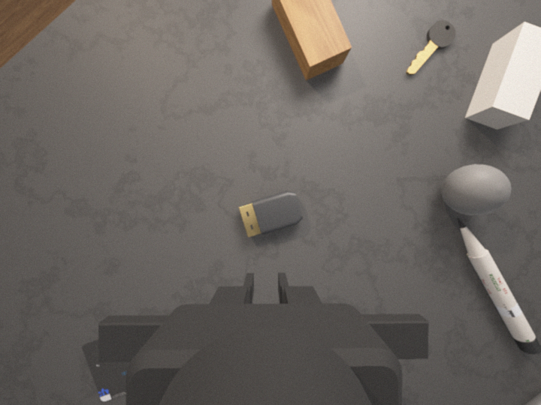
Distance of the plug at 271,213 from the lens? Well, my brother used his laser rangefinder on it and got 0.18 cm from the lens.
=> That 0.18 cm doesn't fit this picture. I'd estimate 0.181 m.
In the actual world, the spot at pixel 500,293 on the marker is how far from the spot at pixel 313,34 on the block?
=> Estimated: 0.258 m.
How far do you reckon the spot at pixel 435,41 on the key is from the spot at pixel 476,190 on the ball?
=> That's roughly 0.131 m.
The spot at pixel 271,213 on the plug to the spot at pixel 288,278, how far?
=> My estimate is 0.062 m.
